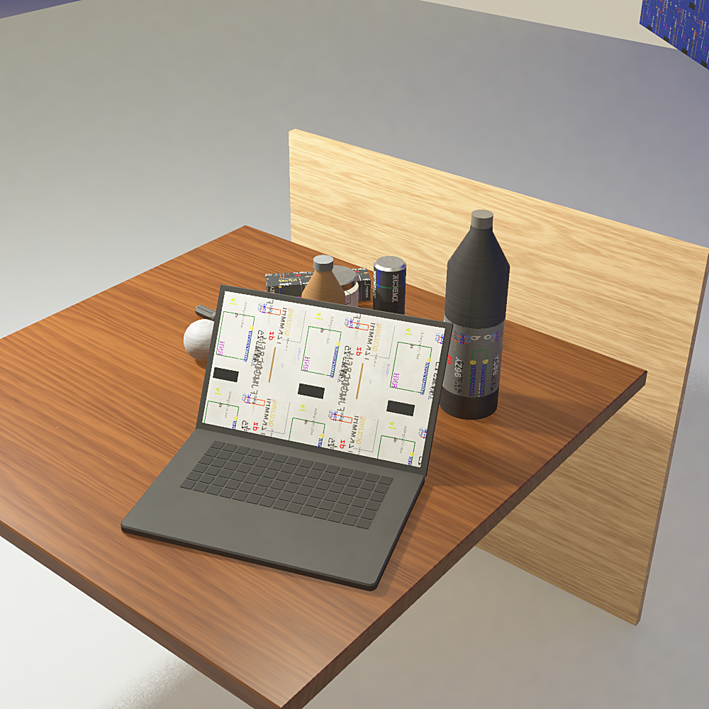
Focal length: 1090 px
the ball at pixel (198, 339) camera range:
171 cm
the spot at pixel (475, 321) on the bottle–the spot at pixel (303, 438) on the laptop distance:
29 cm
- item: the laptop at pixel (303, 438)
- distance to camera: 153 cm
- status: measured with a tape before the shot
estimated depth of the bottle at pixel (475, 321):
153 cm
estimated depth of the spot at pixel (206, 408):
157 cm
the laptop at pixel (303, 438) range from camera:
153 cm
